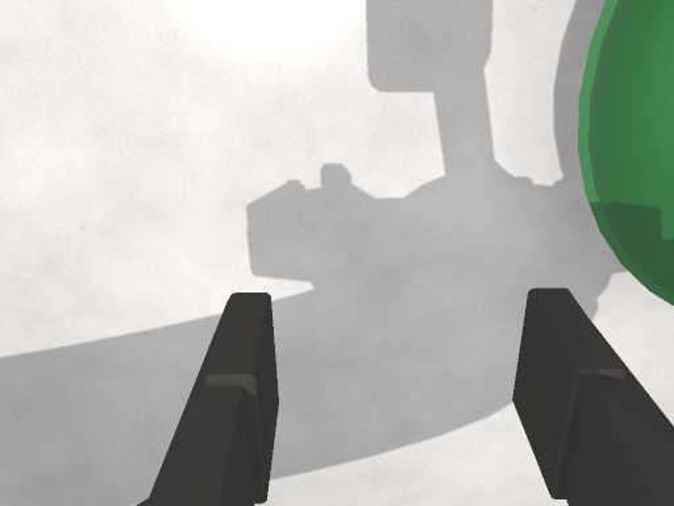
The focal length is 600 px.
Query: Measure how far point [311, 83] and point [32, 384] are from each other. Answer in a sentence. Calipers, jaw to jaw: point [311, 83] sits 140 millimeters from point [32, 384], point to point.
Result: That's given as 140 millimeters.
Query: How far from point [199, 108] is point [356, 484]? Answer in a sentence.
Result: I get 147 millimeters.
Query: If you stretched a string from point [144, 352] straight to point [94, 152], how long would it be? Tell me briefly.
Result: Straight line: 68 millimeters.
